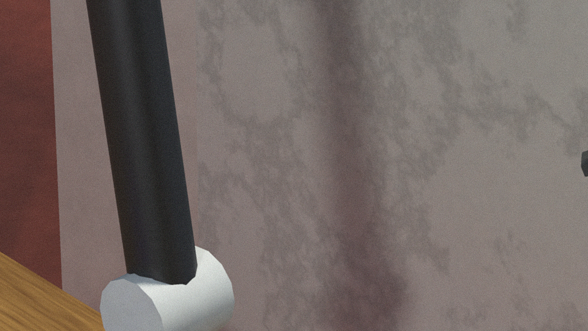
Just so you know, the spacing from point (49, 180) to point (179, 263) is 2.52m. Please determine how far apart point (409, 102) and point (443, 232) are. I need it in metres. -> 0.11m
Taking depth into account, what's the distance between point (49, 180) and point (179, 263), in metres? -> 2.52m
